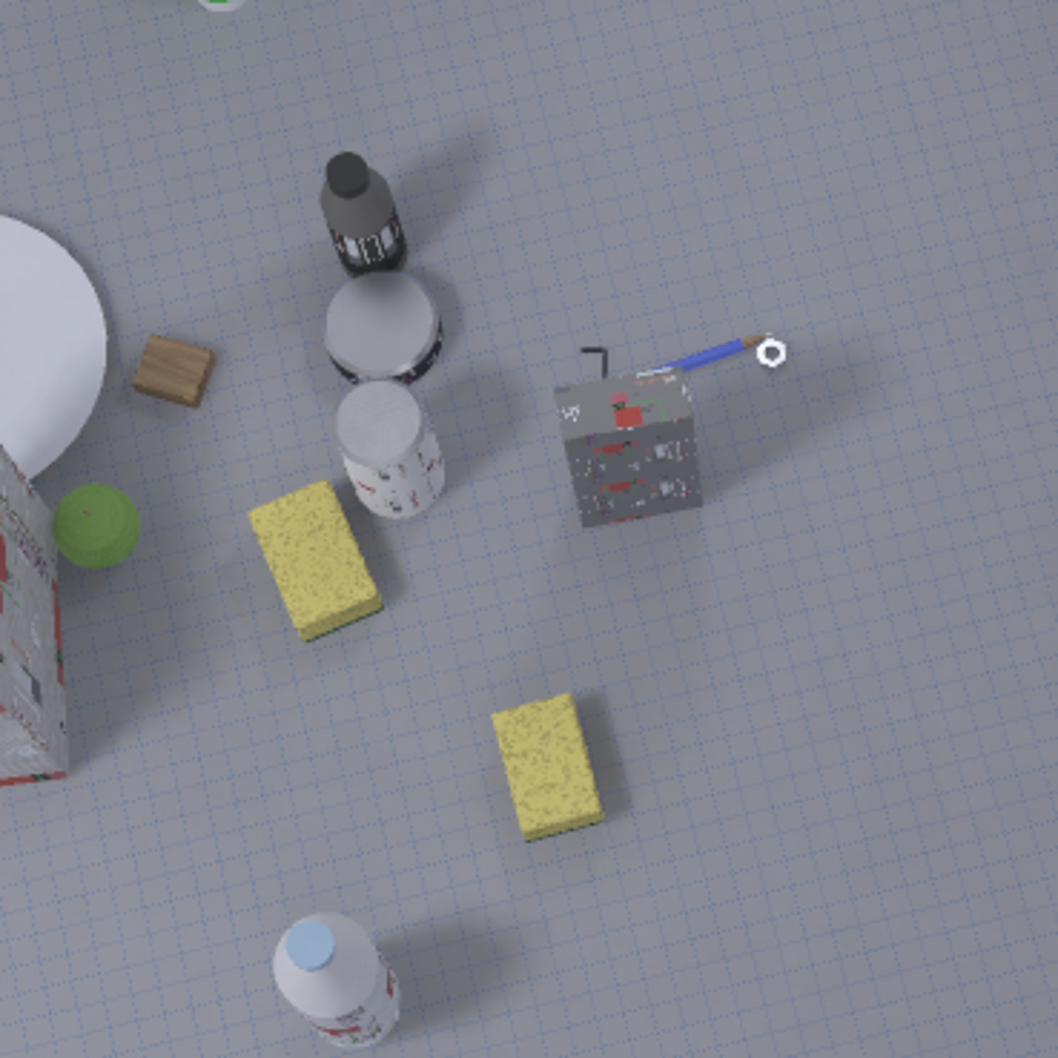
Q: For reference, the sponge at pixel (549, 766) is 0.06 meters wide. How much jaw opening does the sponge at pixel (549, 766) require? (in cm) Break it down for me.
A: Actual size ≈ 6.0 cm (your figure)
So the width is 6.0 cm.
